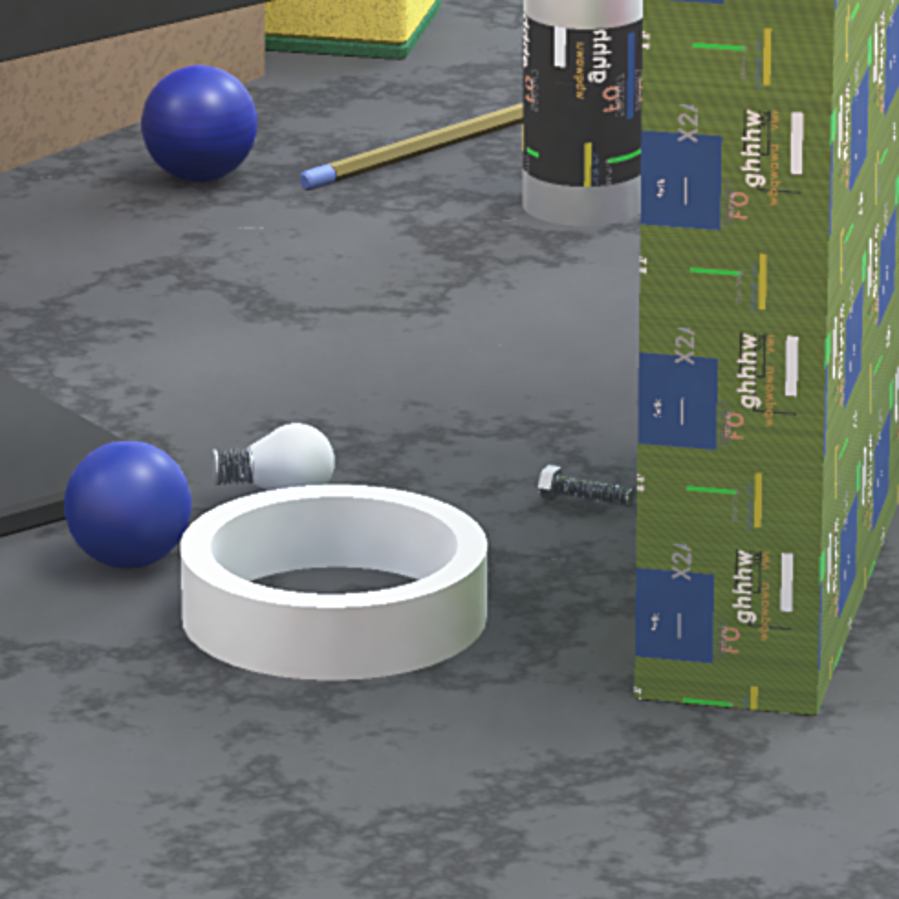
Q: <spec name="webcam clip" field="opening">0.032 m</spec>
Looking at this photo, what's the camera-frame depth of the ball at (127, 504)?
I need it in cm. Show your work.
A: True size ≈ 3.9 cm
Edge pixels: (64, 504), (191, 504)
Size in the image = 191 - 64 = 127 px
Focal length ≈ 5910 px
Distance from the camera = focal length · true size / size in the image = 5910 · 3.9 / 127 = 181.5 cm
